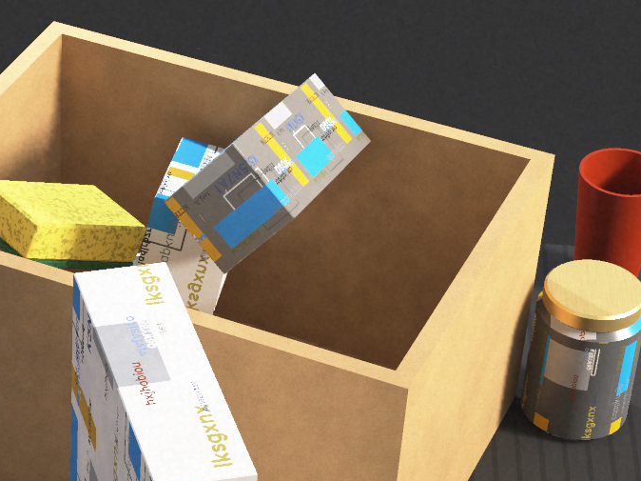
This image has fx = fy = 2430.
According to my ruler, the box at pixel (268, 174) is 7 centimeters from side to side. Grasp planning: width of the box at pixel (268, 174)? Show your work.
True size = 7.0 cm (given)
No estimate is needed, so the answer is 7.0 cm.
